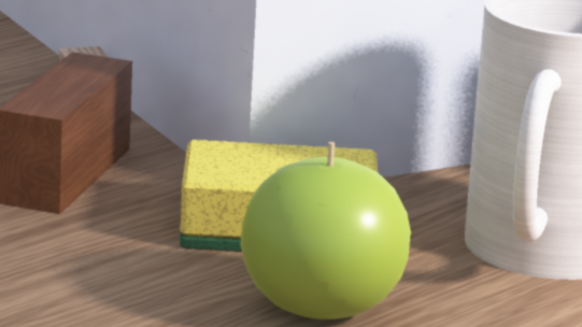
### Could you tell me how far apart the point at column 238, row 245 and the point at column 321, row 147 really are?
7.1 centimetres

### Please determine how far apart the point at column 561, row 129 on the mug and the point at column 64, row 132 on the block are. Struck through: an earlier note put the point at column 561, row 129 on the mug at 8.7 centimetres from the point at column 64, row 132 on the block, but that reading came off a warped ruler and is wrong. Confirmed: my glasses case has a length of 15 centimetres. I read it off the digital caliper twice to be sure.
22.9 centimetres

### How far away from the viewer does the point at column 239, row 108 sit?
113 centimetres

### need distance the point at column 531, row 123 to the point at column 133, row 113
29.3 centimetres

